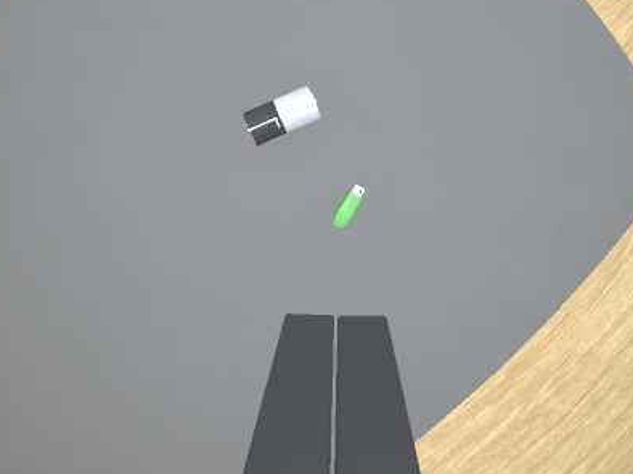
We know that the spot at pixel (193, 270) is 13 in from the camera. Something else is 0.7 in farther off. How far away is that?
13.7 in
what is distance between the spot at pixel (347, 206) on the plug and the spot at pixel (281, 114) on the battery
3.2 in
